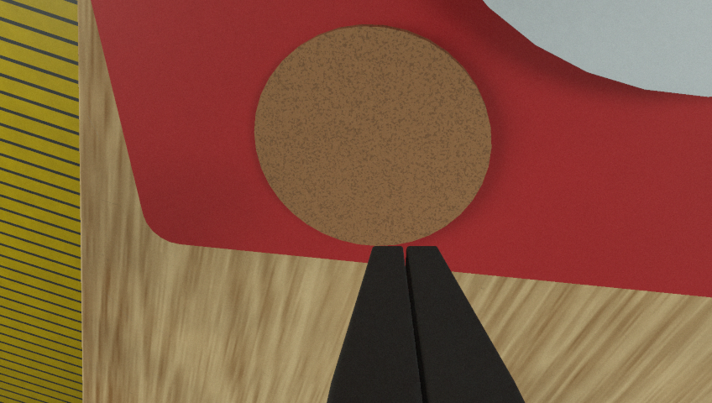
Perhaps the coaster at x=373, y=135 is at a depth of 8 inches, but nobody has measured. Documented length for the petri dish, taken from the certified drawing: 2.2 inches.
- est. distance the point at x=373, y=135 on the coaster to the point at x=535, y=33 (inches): 3
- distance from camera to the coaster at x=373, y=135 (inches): 9
